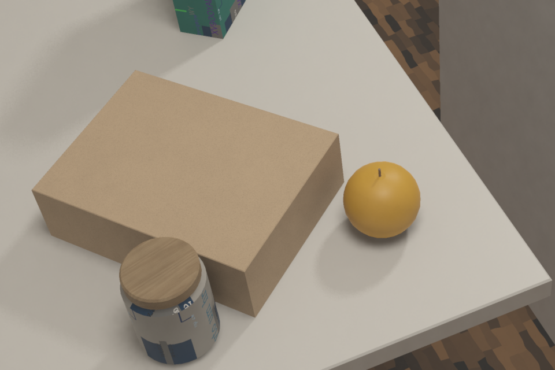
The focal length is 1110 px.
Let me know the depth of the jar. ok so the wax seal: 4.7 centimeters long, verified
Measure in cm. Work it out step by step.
True size: about 12.5 cm
Opposite edges: (149, 240), (189, 361)
Size in the image = sqrt((189 - 149)^2 + (361 - 240)^2) = 127 px
Depth = focal length * true size / size in the image = 1110 * 12.5 / 127 = 109.3 cm
